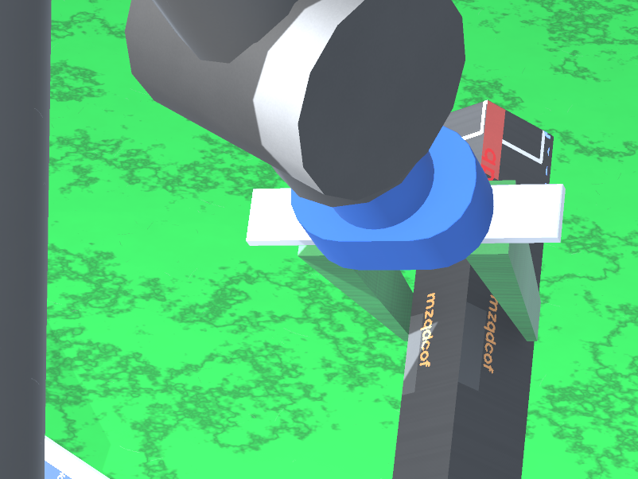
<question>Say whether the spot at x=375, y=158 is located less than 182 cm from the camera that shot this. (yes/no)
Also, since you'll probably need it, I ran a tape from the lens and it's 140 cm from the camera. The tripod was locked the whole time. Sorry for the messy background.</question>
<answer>Yes.</answer>
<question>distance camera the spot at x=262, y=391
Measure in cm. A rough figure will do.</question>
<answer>434 cm.</answer>
